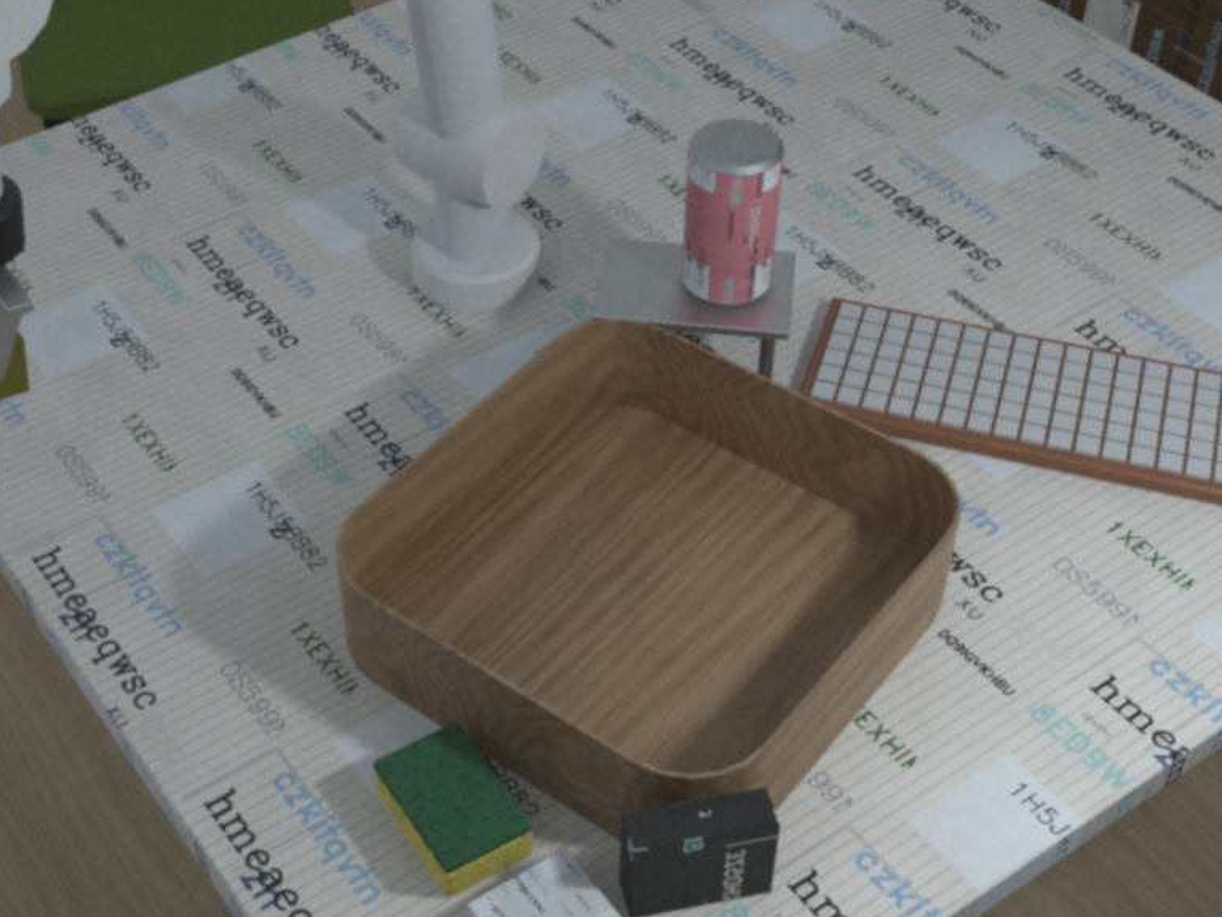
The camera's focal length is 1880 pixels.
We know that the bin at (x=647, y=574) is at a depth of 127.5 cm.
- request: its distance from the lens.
127.5 cm.
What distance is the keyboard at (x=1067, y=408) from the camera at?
~136 cm.
